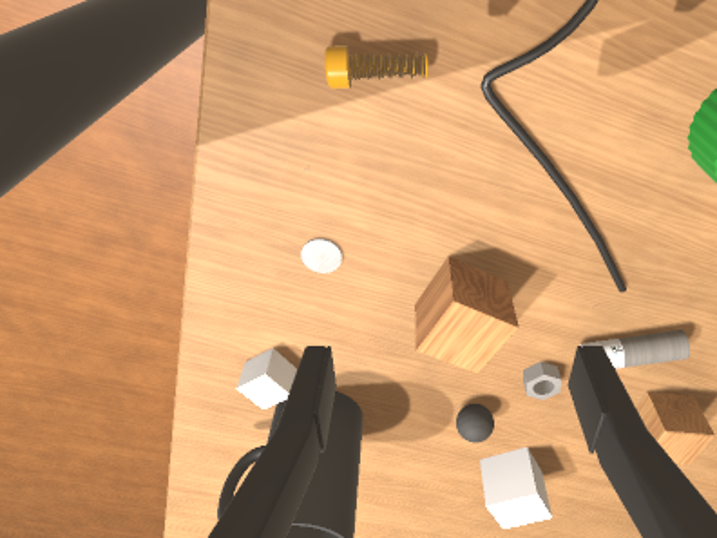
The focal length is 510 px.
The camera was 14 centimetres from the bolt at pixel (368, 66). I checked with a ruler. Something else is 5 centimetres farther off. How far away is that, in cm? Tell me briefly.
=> That would be 19 centimetres.
